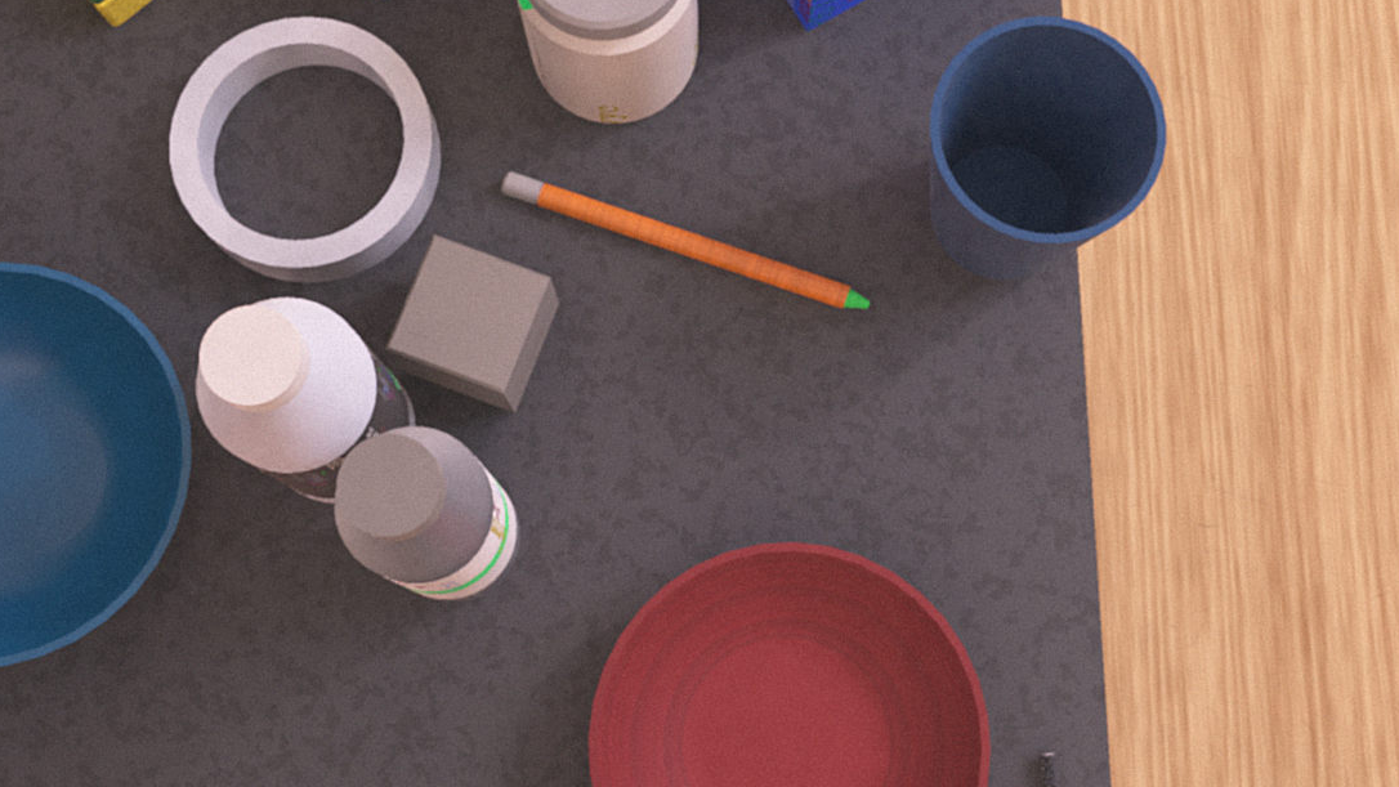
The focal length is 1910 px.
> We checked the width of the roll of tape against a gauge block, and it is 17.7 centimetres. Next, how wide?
17.7 centimetres wide.
